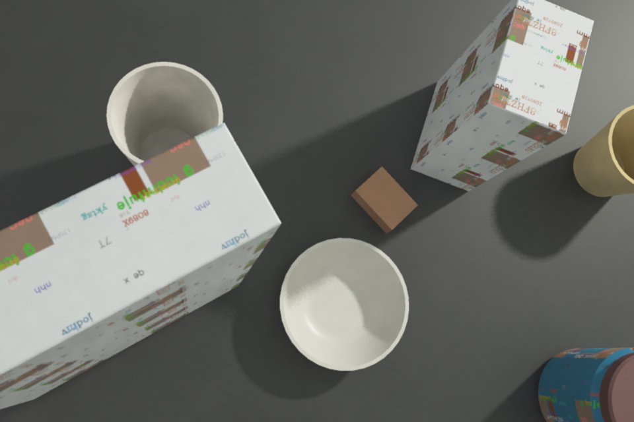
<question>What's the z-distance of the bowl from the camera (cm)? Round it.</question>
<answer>59 cm</answer>
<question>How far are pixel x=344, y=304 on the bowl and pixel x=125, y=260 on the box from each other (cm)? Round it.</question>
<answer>33 cm</answer>
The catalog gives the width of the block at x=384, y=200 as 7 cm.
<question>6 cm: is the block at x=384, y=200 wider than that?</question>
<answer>Yes</answer>
